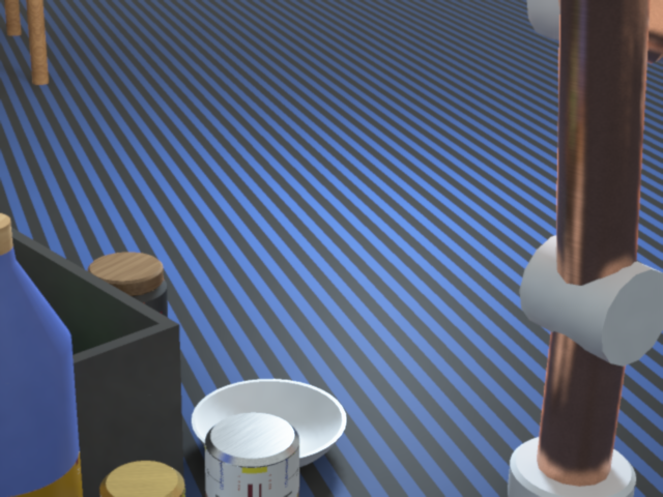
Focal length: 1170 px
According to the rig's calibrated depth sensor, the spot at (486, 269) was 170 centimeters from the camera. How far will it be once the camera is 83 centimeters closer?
87 centimeters
